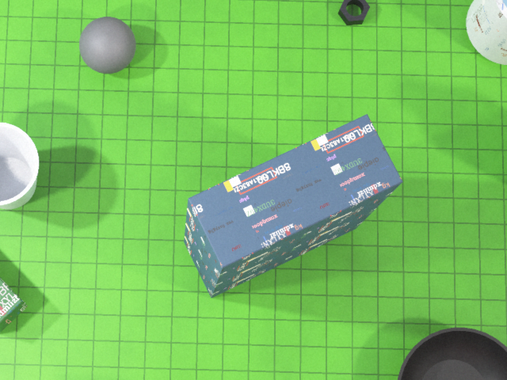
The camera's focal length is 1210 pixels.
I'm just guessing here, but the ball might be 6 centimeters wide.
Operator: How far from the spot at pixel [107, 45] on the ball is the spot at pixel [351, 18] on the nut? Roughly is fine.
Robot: 24 centimeters
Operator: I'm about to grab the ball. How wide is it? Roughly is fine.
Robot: 5 centimeters
